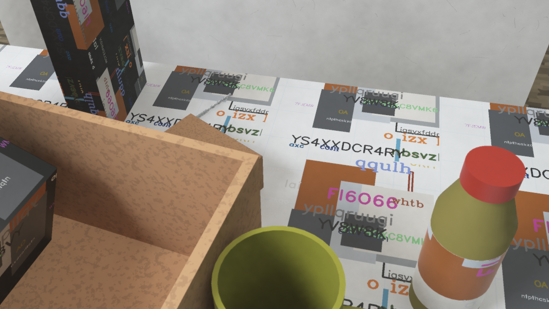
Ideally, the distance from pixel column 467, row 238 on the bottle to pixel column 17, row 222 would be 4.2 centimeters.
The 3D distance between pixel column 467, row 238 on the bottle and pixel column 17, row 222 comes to 26 centimeters.
